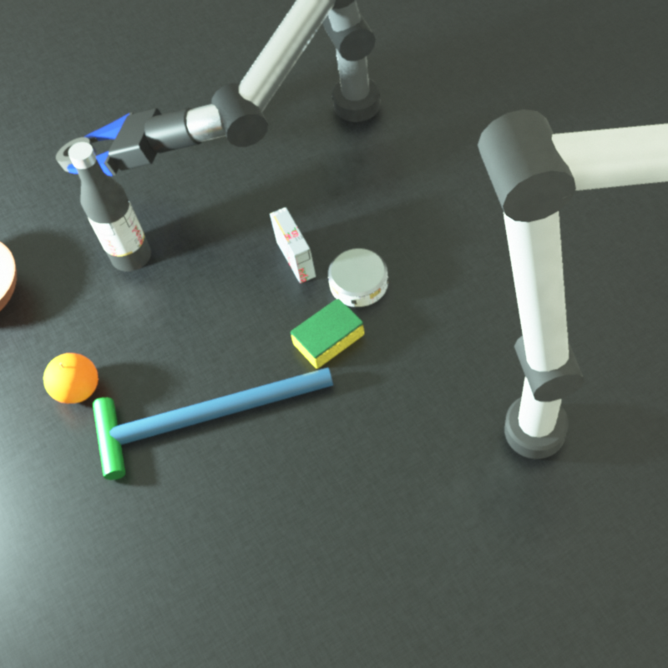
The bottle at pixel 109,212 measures 0.06 metres across.
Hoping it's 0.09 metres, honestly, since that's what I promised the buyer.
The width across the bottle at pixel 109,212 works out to 0.06 metres.
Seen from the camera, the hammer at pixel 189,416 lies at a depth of 1.26 metres.
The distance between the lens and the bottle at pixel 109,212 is 1.29 metres.
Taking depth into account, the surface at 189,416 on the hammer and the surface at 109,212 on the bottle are 0.3 metres apart.
